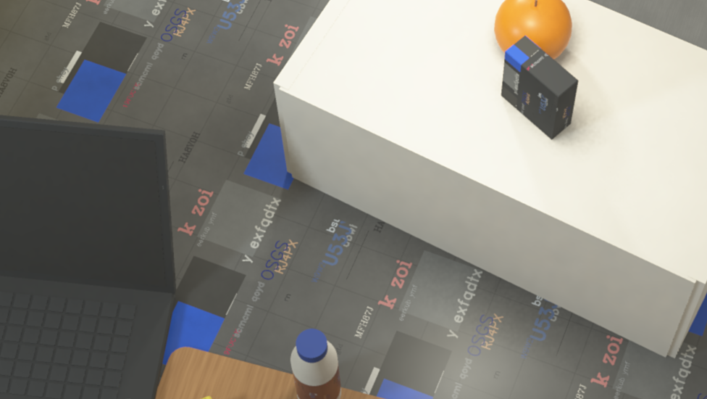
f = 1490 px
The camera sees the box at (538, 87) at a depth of 4.6 feet.
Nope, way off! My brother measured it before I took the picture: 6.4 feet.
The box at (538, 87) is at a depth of 6.4 feet.
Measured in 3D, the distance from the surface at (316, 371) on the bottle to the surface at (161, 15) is 2.5 feet.
